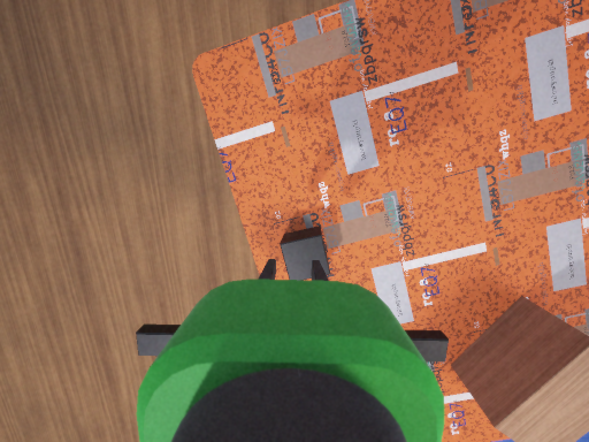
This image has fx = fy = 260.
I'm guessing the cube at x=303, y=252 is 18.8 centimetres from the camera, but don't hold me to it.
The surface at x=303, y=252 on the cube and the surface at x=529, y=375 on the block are 19.1 centimetres apart.
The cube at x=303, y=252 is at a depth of 20.4 centimetres.
